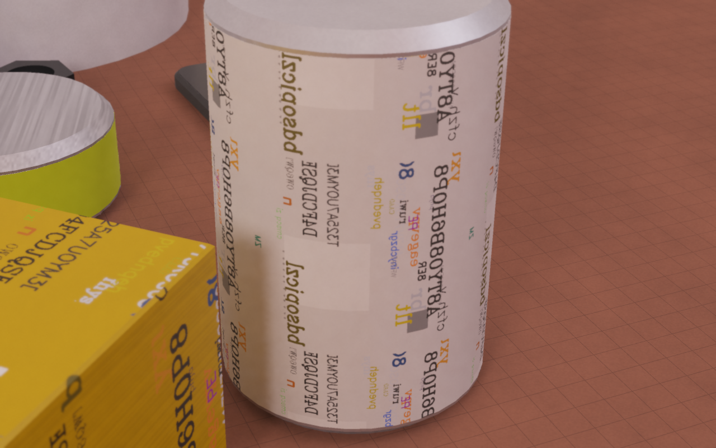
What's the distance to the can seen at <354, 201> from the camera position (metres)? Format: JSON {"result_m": 0.252}
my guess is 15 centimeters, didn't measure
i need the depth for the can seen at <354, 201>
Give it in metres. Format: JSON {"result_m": 0.252}
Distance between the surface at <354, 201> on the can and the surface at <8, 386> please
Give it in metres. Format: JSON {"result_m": 0.092}
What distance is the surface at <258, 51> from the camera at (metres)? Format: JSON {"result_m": 0.242}
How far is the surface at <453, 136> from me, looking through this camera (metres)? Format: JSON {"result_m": 0.252}
